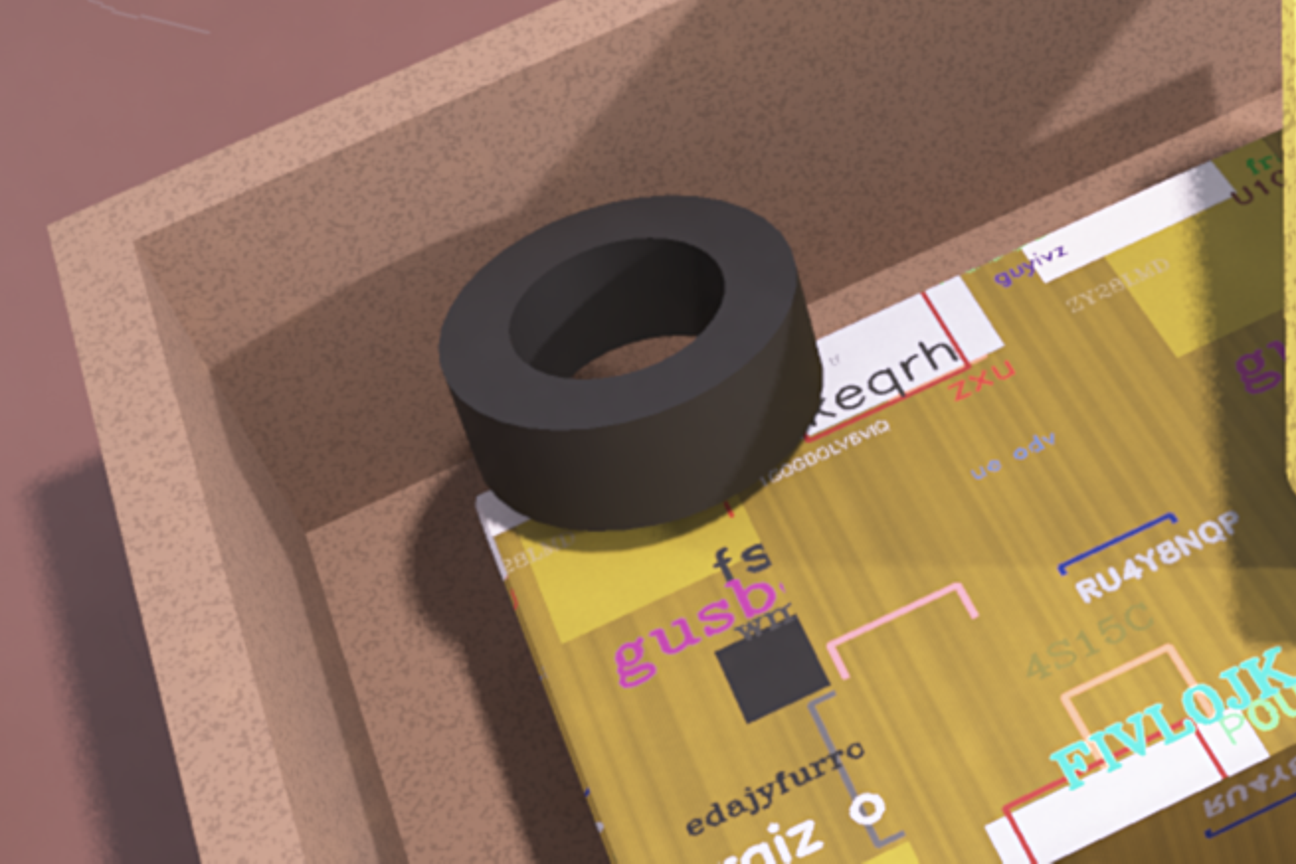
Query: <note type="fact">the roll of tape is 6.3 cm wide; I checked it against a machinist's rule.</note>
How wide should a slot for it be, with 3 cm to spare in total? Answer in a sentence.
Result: That would be 9.3 cm.
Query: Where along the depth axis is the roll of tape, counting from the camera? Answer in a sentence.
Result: That's 45.6 cm.
